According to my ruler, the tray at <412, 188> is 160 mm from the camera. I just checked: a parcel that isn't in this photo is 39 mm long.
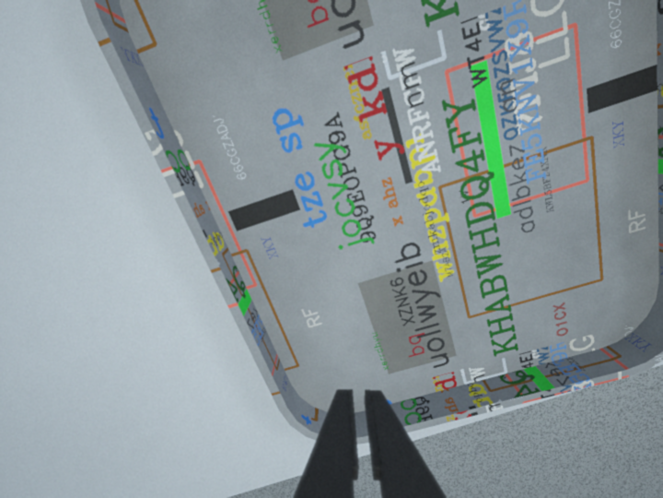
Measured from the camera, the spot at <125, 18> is 137 mm away.
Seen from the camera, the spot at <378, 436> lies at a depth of 72 mm.
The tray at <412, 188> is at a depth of 160 mm.
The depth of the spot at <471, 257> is 172 mm.
